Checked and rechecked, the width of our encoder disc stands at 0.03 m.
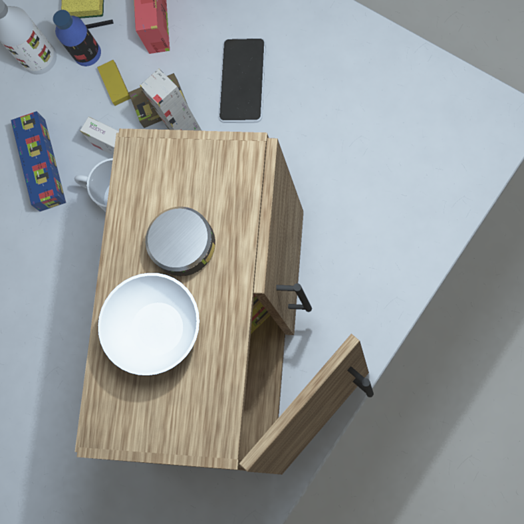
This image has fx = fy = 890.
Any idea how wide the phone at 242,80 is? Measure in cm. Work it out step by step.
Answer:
Depth ~ 156.2 cm
Opposite edges: (221, 79), (263, 81)
Size in pixels = sqrt((263 - 221)**2 + (81 - 79)**2) = 42 px
Real size = depth * size in pixels / focal length = 156.2 * 42 / 890 = 7.4 cm
